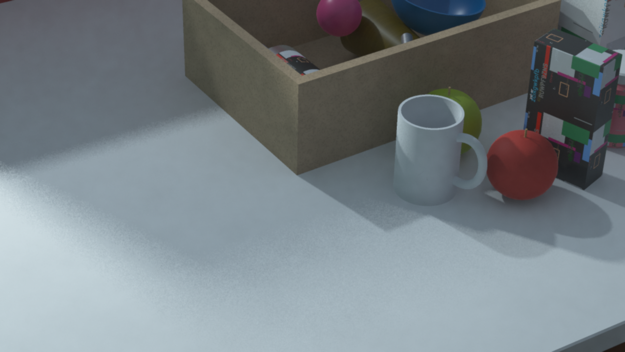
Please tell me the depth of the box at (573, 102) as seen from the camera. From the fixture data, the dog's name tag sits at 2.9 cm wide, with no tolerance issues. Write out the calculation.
Physical span ~ 9.5 cm
Edges: (527, 102), (611, 116)
Apparent span = sqrt((611 - 527)**2 + (116 - 102)**2) = 85 px
Focal length ~ 1380 px
Distance from the camera = focal length * physical span / apparent span = 1380 * 9.5 / 85 = 154.2 cm
